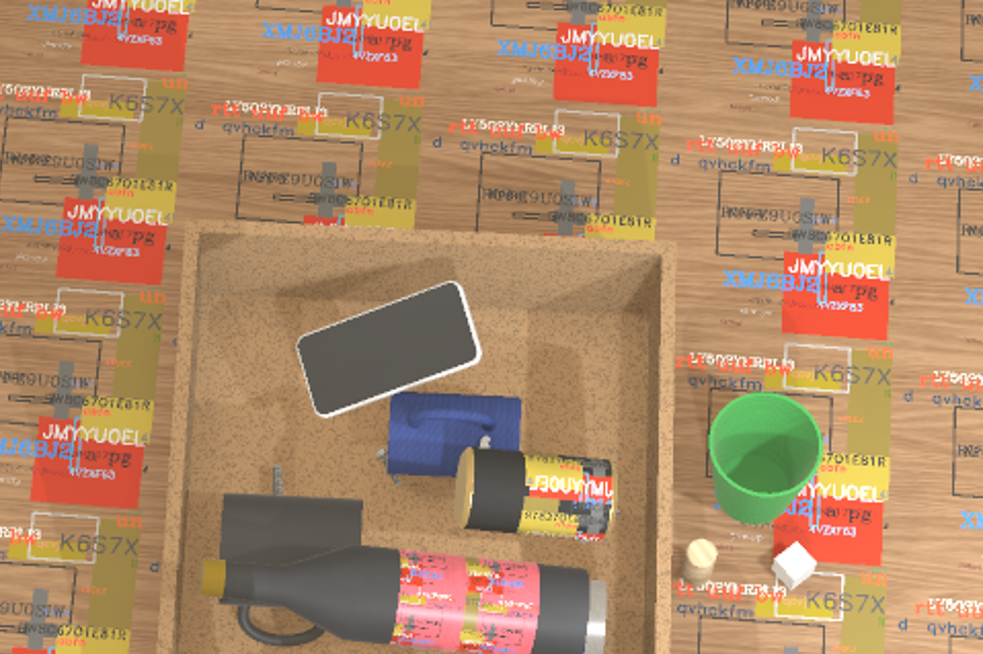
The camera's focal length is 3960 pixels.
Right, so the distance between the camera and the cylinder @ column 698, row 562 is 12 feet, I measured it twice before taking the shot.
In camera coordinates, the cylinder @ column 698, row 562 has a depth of 12 feet.
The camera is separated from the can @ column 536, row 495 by 12 feet.
